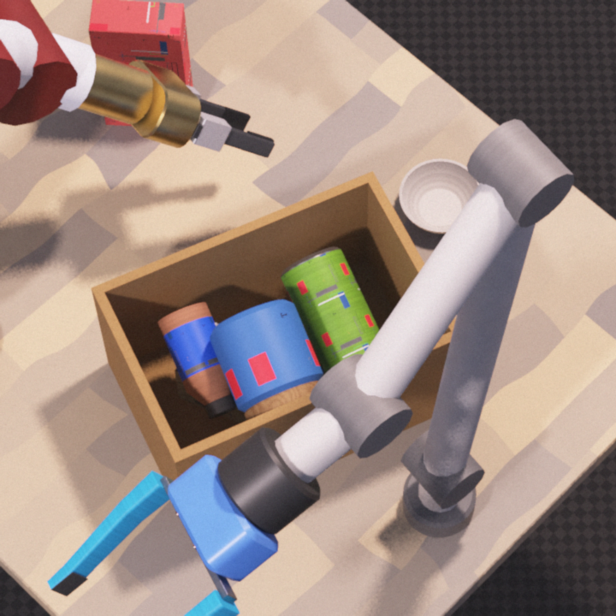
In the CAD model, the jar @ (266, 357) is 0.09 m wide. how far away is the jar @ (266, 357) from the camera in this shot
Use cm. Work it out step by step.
Real span: about 9.0 cm (as stated)
Opposite edges: (224, 374), (308, 339)
Apparent span = sqrt((308 - 224)^2 + (374 - 339)^2) = 91 px
Focal length: about 2130 px
Depth = focal length * real span / apparent span = 2130 * 9.0 / 91 = 210.7 cm
